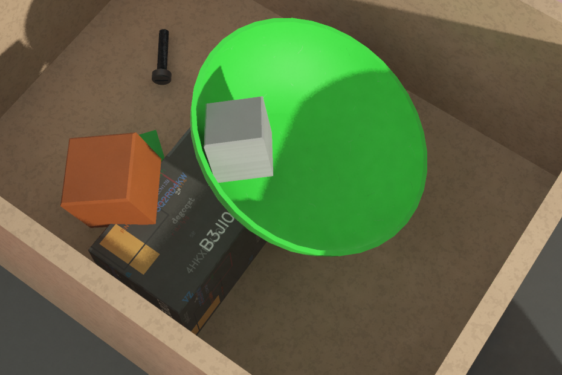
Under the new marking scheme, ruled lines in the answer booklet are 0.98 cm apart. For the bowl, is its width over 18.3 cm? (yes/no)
No
